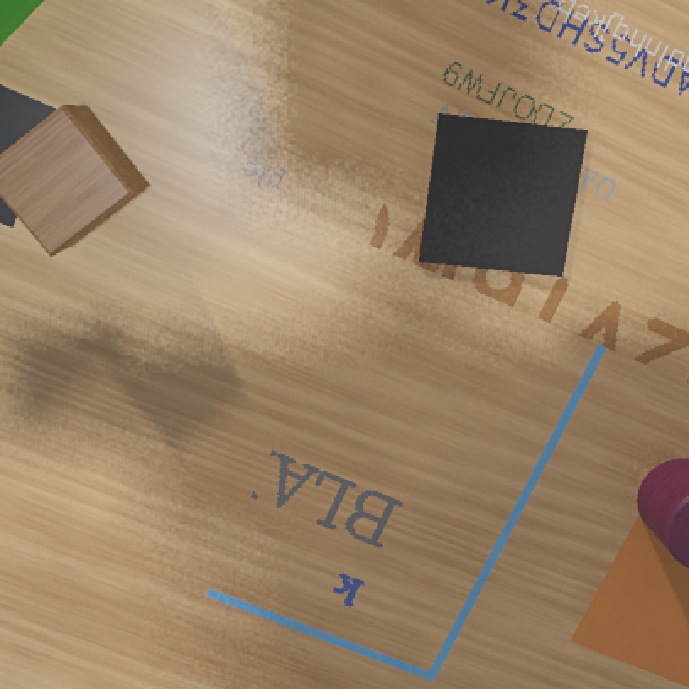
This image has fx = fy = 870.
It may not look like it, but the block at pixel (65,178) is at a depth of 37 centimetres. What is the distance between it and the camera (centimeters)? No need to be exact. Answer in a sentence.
The depth is 37 centimetres.
